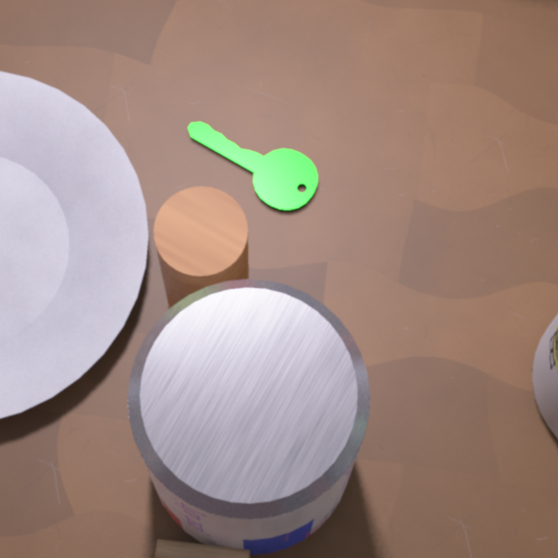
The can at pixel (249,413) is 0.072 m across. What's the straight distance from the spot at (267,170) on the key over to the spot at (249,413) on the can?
Approximately 0.157 m.
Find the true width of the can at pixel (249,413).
0.072 m.
